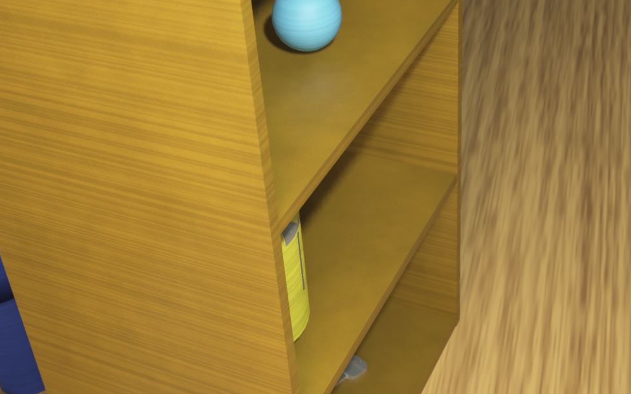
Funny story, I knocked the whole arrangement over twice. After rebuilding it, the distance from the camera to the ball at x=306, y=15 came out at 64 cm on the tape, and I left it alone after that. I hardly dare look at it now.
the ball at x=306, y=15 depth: 64 cm
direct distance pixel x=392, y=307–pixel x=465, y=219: 15.4 cm
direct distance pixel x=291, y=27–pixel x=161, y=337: 20.9 cm
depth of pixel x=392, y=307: 93.4 cm
